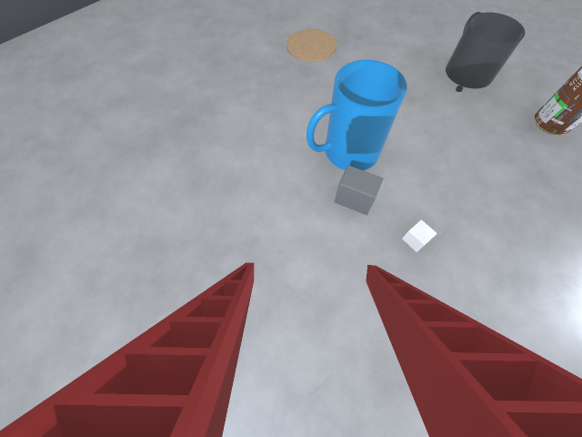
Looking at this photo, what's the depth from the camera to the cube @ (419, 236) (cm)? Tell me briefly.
33.8 cm from the camera.

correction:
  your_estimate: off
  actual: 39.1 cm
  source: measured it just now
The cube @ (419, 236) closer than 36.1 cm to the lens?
no

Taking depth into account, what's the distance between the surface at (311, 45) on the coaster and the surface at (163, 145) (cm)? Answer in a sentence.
It comes to 38.7 cm.

